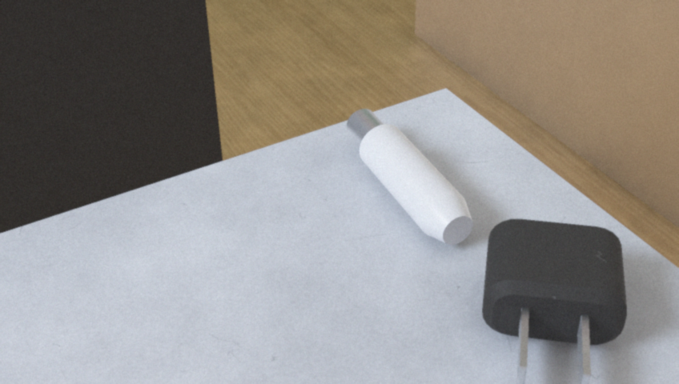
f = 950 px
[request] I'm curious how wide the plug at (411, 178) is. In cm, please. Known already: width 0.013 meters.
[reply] 1.3
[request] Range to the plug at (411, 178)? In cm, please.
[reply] 25
